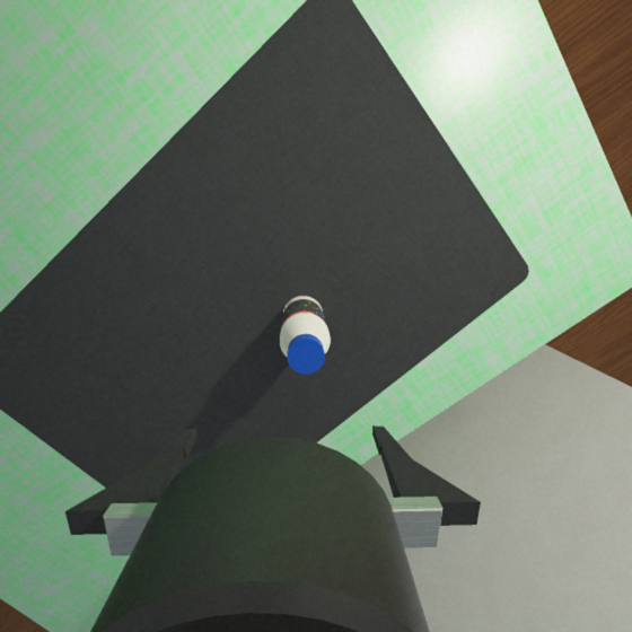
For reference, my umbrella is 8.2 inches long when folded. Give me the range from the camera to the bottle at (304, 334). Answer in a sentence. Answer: The camera sees the bottle at (304, 334) at a depth of 10.7 inches.
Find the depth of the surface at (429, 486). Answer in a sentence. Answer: Along the camera's viewing axis, the surface at (429, 486) is 5.1 inches out.
